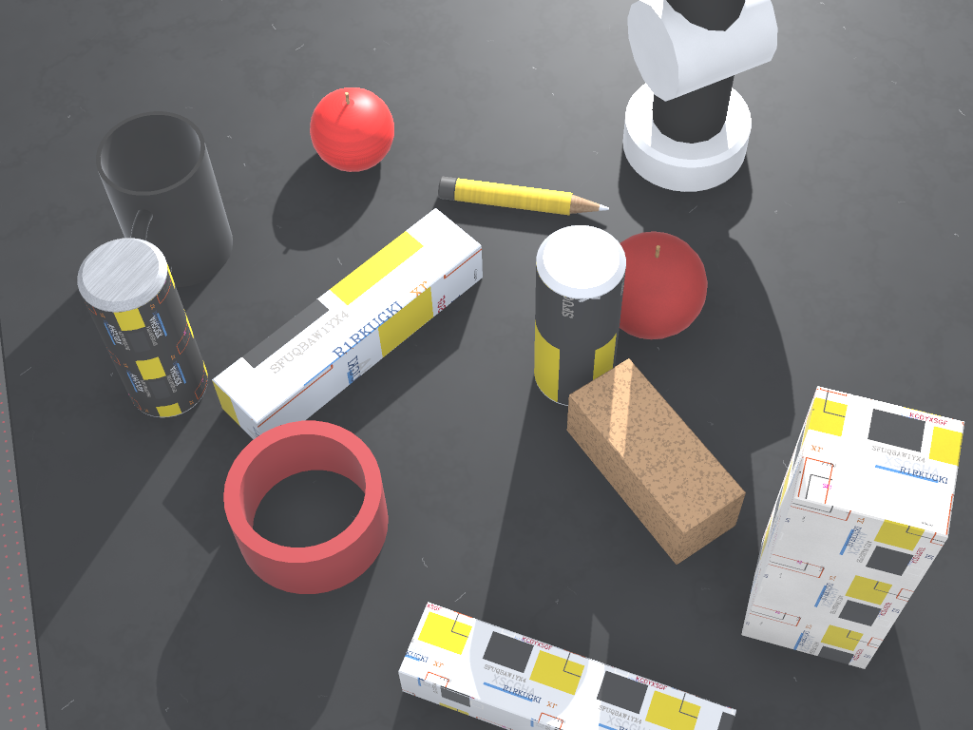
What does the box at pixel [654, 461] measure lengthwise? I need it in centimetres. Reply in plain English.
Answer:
The longest visible dimension of the box at pixel [654, 461] is 12.3 centimeters.
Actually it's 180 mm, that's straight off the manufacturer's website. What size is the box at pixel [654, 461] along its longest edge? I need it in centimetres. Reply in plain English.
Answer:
The overall length of the box at pixel [654, 461] works out to 18 centimeters.
